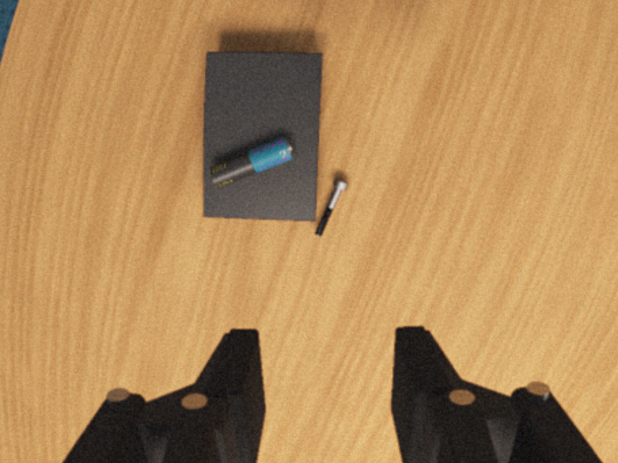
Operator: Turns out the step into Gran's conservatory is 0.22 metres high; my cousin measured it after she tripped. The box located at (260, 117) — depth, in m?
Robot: 0.268 metres.
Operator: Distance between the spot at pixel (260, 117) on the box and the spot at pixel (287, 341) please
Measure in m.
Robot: 0.173 metres.
